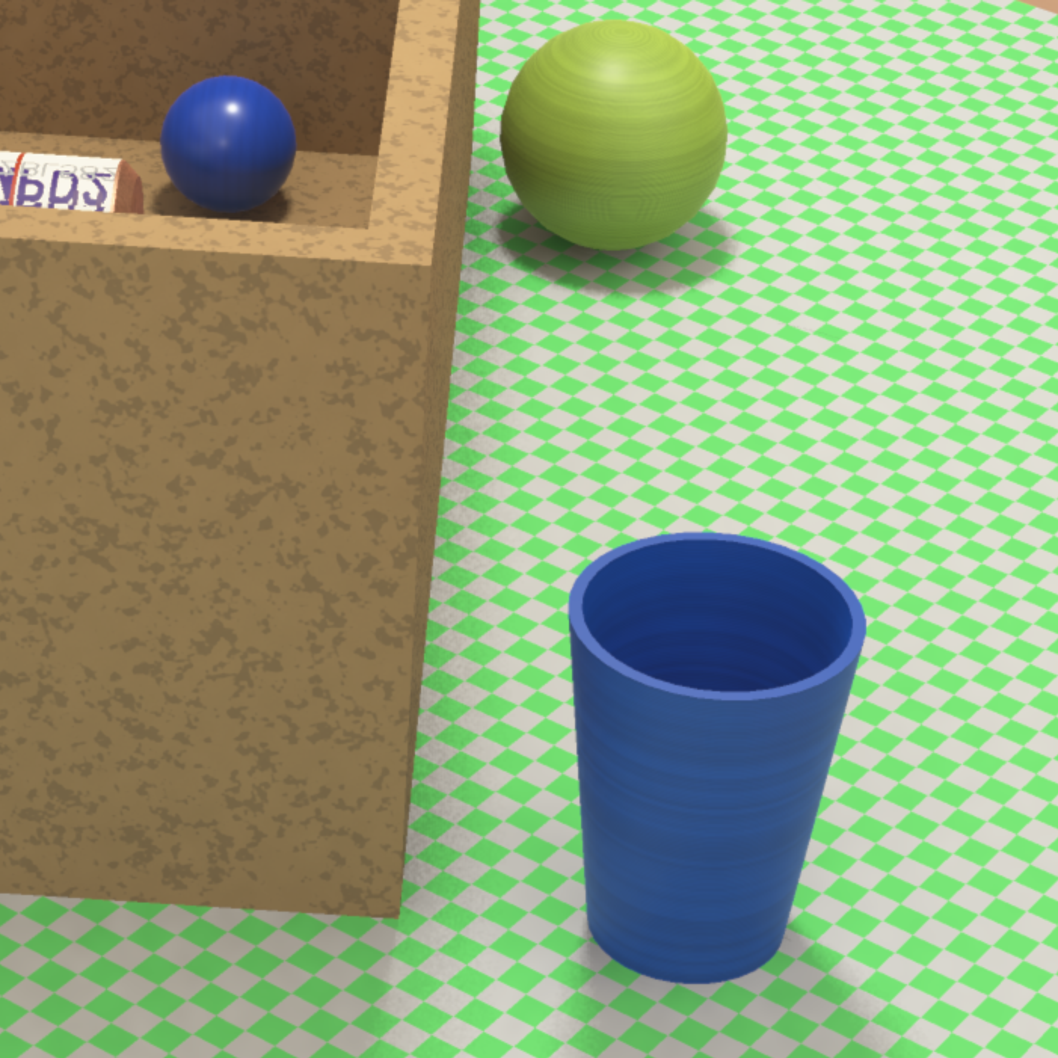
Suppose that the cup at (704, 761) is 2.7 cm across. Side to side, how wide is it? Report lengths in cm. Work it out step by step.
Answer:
True size = 2.7 cm (given)
Answer: 2.7 cm
